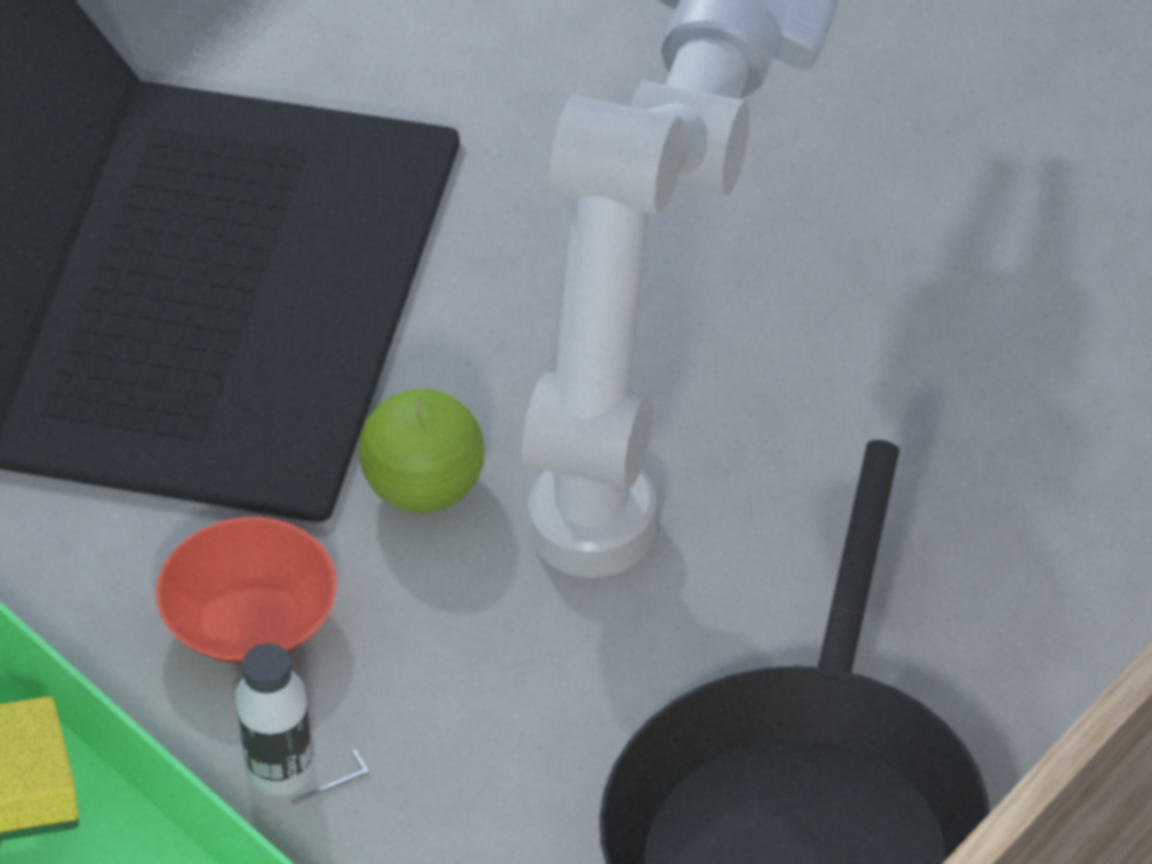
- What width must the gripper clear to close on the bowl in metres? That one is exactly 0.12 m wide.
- 0.12 m.
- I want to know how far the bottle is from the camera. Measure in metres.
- 3.78 m.
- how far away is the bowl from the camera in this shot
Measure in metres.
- 3.95 m.
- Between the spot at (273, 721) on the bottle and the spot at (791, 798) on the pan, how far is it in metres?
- 0.34 m.
